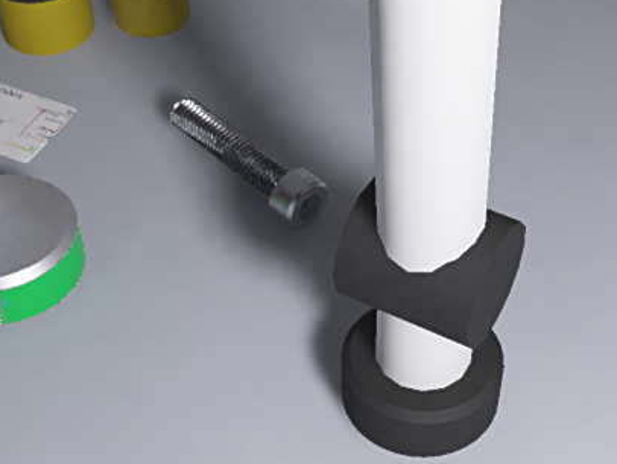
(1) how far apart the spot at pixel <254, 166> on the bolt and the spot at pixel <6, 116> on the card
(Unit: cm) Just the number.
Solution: 17.1
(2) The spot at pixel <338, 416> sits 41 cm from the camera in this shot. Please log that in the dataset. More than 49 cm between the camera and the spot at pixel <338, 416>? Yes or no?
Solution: no
